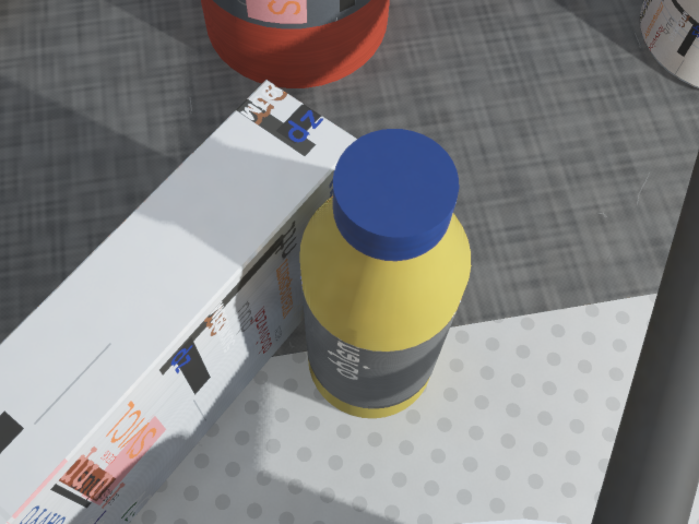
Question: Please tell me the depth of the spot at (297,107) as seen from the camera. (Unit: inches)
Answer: 9.9 in

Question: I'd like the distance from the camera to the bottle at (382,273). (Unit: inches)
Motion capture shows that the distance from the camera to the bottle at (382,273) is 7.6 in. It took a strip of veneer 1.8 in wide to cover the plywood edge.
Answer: 7.6 in

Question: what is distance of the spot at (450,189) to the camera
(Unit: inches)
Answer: 7.1 in

